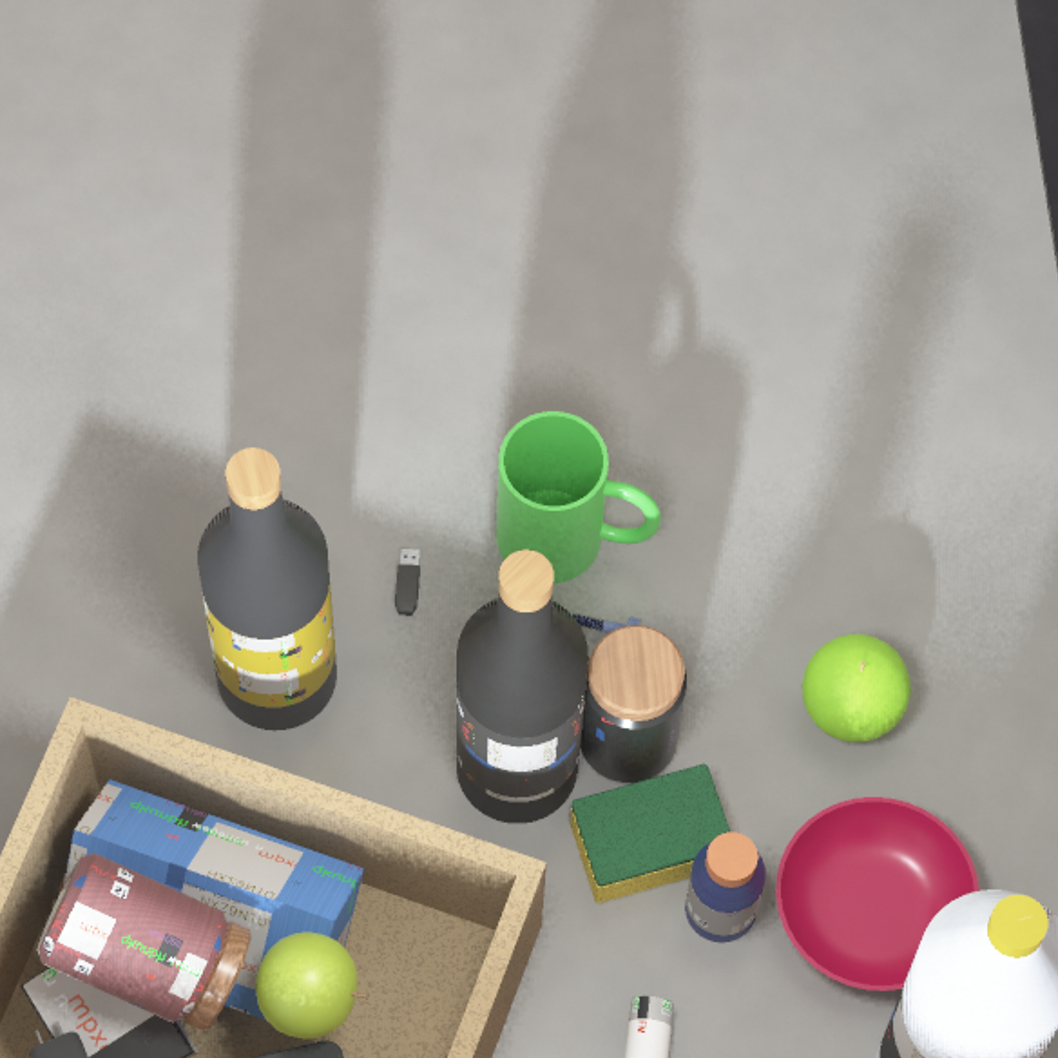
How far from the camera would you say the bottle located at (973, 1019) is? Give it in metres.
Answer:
1.97m
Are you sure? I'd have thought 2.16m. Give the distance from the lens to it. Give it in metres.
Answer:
1.97m
